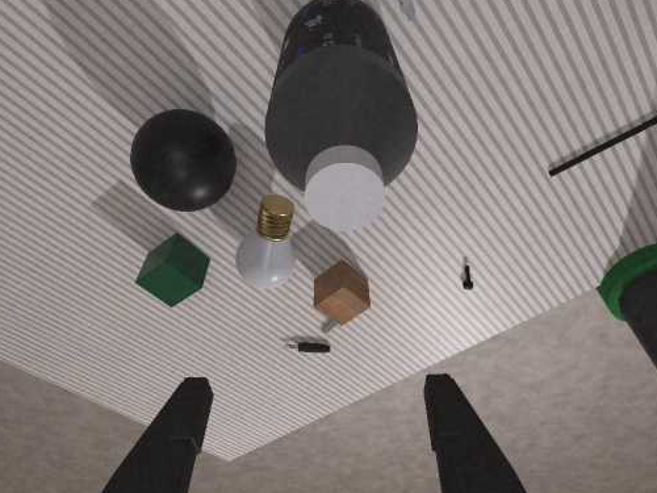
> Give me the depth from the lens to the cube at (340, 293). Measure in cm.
The camera is 38.6 cm from the cube at (340, 293).
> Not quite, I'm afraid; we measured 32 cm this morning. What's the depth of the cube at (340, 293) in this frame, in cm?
32 cm from the camera.
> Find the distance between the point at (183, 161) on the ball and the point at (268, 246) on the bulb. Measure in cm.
It comes to 8 cm.
